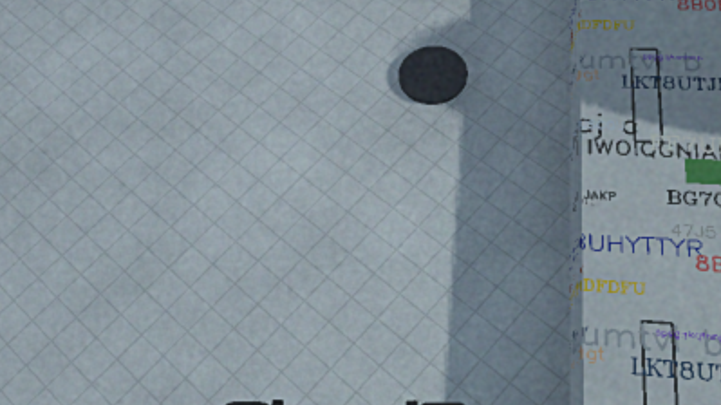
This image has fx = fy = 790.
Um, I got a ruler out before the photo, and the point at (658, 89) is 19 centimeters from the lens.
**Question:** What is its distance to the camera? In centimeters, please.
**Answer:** 19 centimeters

